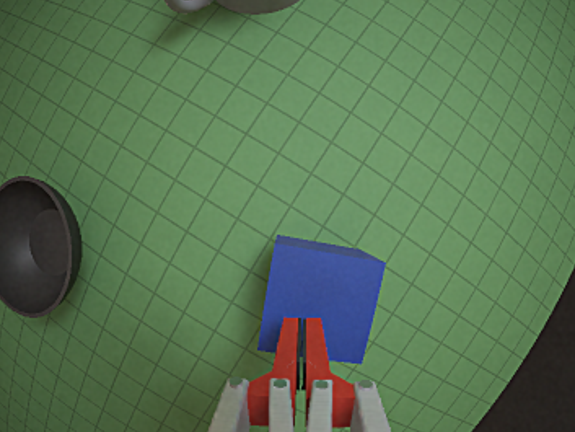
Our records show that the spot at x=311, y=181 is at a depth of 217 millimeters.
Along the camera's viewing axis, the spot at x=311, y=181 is 217 millimeters out.
